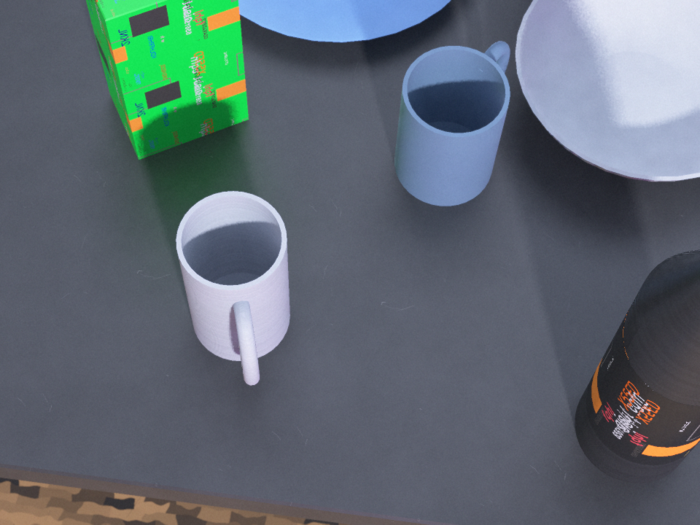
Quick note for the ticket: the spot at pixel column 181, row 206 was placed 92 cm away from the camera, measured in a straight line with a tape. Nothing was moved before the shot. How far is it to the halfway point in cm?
46
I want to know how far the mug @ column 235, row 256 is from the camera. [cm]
87.1
